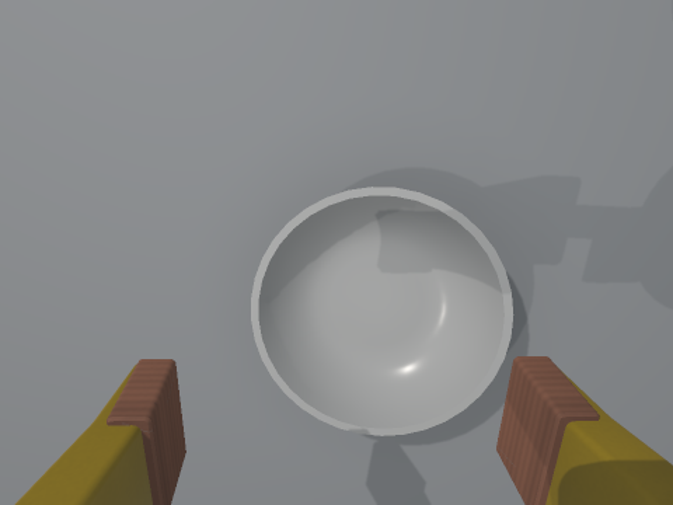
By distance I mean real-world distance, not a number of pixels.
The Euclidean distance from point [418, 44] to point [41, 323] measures 20.7 cm.
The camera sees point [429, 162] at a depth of 18.5 cm.
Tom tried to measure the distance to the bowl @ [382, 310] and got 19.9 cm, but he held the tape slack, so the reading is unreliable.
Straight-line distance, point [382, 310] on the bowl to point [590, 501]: 11.6 cm.
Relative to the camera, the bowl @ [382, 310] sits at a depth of 19.3 cm.
